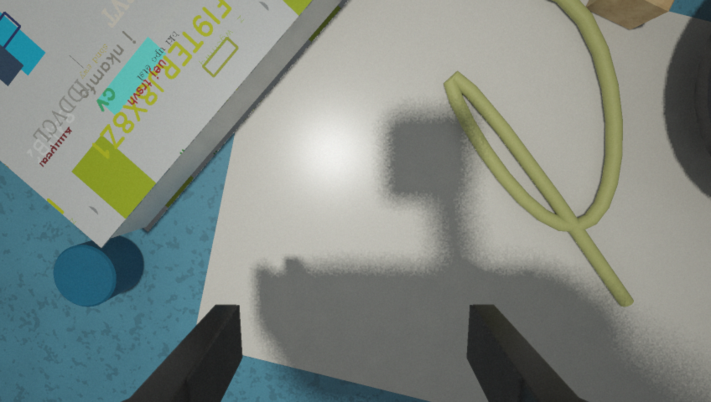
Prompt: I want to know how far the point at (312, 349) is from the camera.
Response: 18.7 cm

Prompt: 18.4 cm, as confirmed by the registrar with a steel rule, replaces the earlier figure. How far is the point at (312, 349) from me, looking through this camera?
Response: 18.4 cm

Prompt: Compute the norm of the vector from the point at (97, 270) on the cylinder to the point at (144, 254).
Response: 2.3 cm

